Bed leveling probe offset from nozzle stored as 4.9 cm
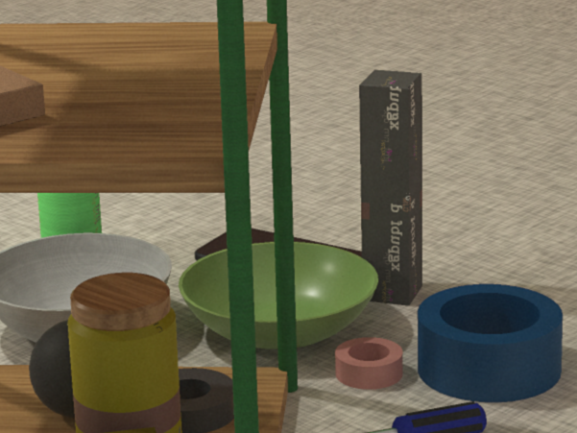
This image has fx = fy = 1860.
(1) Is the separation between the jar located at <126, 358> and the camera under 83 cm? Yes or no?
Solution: No
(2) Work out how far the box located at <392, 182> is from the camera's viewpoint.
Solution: 152 cm
